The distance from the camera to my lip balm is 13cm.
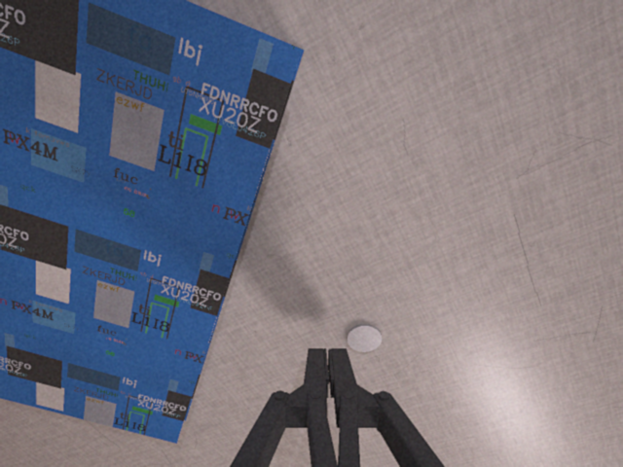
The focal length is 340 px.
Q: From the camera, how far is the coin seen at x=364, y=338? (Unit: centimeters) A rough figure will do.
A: The depth is 19cm.
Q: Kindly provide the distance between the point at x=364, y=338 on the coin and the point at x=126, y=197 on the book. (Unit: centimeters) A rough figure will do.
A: It comes to 14cm.
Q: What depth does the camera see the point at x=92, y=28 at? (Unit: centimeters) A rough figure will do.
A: Approximately 12cm.
